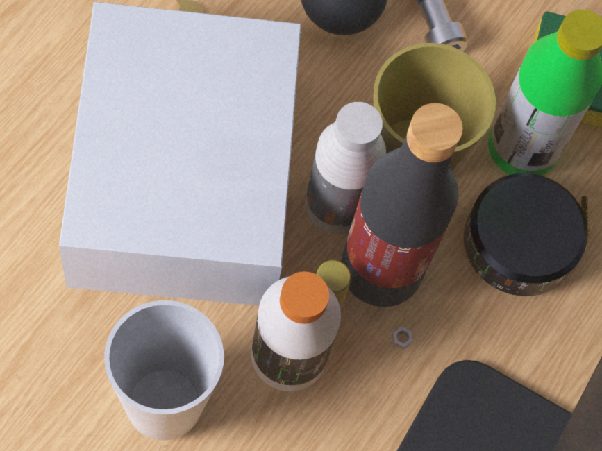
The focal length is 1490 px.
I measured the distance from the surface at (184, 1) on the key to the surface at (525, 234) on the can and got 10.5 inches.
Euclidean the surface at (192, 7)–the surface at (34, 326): 9.2 inches.
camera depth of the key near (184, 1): 37.6 inches.
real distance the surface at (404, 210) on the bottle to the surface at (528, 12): 10.4 inches.
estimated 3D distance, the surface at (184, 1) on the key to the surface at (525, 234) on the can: 10.5 inches.
